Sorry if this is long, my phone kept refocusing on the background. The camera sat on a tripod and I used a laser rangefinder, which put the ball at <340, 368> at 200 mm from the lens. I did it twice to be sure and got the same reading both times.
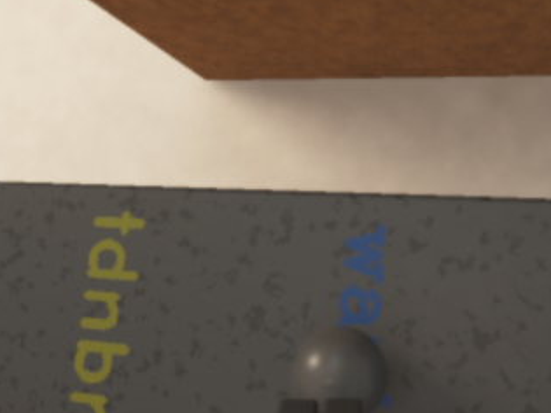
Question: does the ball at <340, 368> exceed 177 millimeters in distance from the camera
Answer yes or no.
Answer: Yes

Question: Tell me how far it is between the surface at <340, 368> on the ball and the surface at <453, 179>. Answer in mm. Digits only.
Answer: 1088

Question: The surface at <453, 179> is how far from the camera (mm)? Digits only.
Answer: 1219

